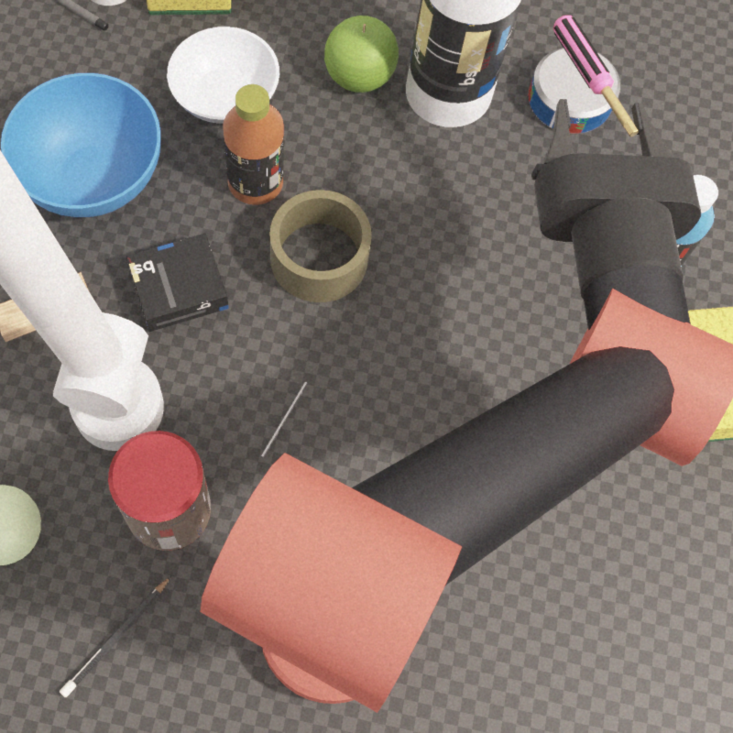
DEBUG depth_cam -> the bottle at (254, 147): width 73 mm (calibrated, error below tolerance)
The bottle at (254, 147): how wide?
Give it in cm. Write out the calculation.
Physical span: about 7.3 cm (as stated)
Answer: 7.3 cm
